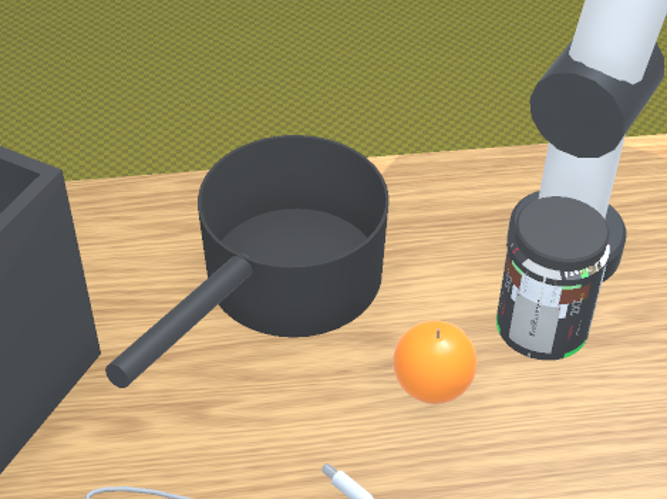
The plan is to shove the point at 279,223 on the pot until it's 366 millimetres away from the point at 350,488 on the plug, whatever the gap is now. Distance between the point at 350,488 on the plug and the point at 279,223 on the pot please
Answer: 312 millimetres
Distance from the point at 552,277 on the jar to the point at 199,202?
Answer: 314 millimetres
